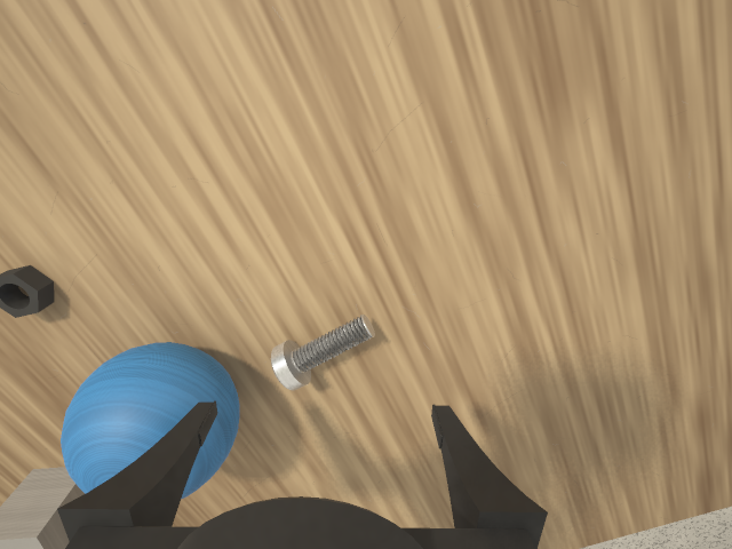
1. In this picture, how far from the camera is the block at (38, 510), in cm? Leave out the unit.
20
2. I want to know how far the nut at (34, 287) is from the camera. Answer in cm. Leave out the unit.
16.8
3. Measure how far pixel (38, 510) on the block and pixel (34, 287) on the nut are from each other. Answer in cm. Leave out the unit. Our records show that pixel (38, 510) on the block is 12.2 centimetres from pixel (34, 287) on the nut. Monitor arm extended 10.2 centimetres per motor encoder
12.2
